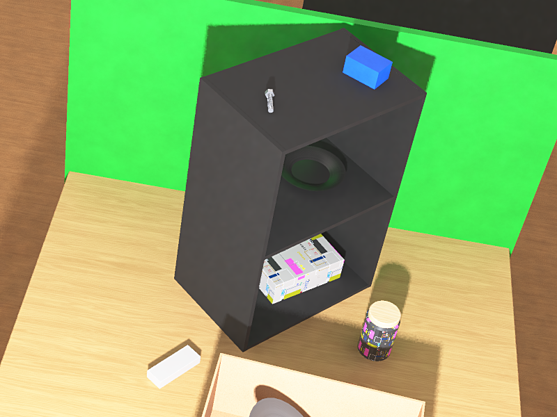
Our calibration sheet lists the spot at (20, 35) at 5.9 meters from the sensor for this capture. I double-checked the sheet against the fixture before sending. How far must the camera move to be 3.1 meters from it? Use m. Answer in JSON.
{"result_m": 2.8}

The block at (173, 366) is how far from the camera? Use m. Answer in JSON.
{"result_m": 3.05}

